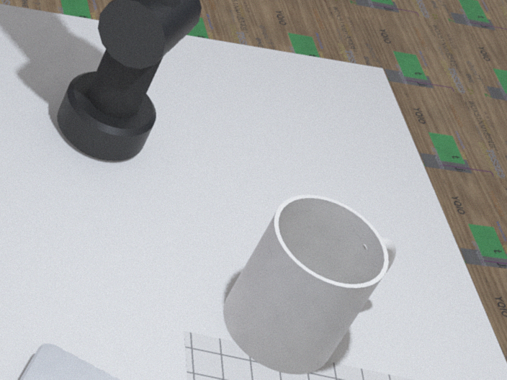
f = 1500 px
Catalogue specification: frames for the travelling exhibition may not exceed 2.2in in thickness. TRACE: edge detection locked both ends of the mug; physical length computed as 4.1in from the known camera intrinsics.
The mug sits 32.6in from the camera.
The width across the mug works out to 2.7in.
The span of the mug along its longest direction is 4.1in.
